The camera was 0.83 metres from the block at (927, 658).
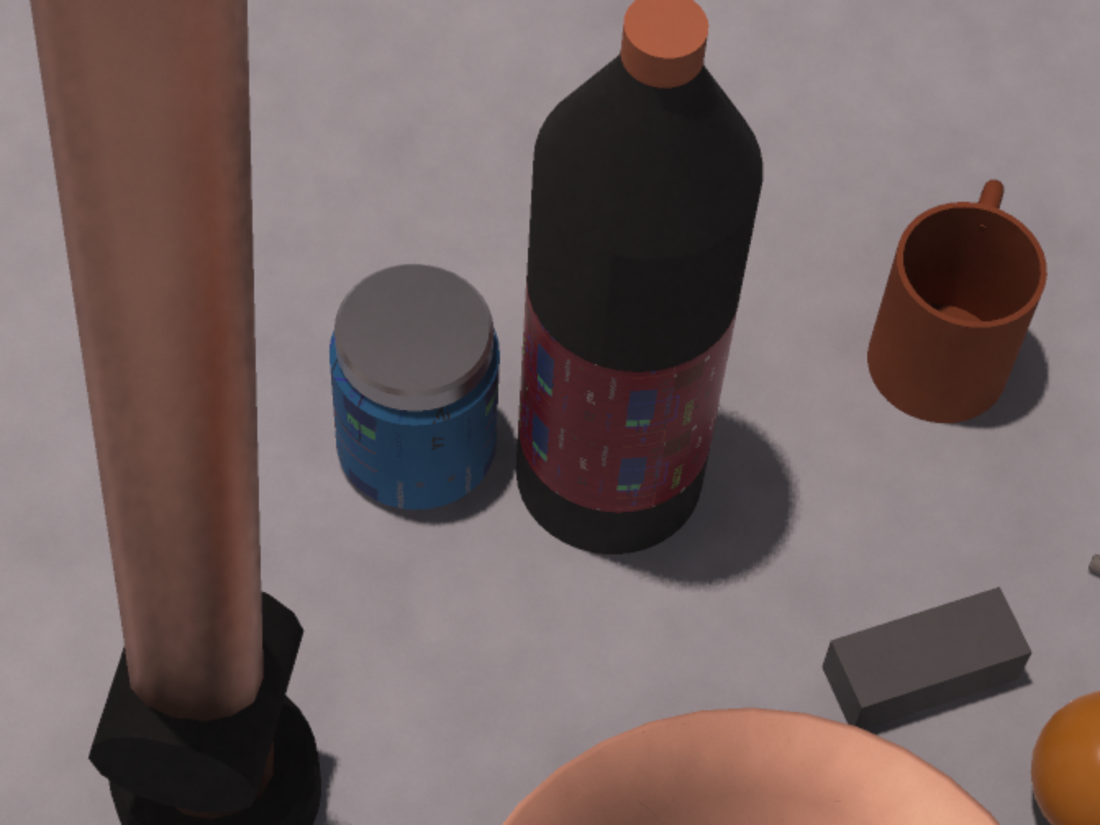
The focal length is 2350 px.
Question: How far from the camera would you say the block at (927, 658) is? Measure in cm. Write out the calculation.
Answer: Depth = 83.0 cm (given)
So the depth is 83.0 cm.
